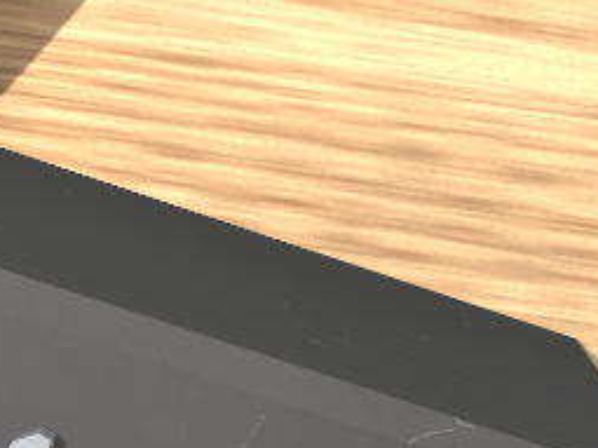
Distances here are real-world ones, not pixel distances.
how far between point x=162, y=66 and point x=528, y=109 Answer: 0.048 m
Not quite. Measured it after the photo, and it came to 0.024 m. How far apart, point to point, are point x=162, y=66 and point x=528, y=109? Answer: 0.024 m
